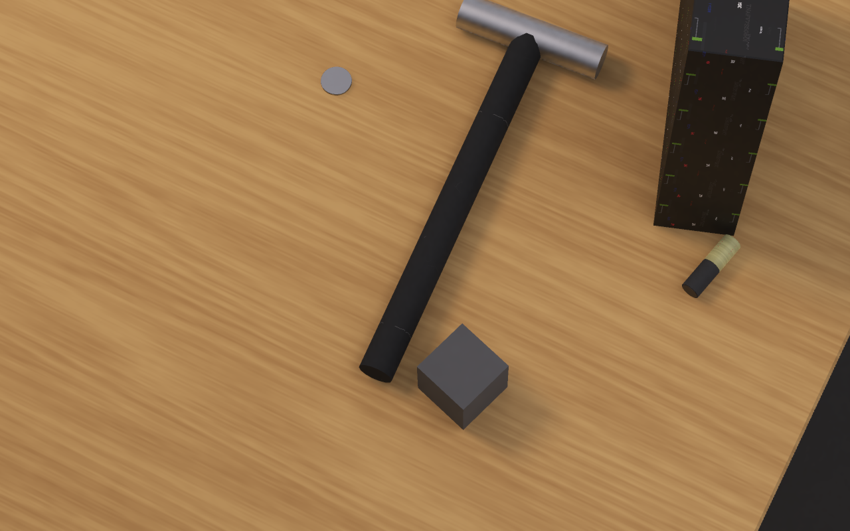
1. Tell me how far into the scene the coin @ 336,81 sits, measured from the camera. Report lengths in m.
1.7 m
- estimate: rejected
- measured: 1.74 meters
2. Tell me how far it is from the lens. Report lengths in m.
1.74 m
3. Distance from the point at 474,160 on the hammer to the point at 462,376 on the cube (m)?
0.17 m
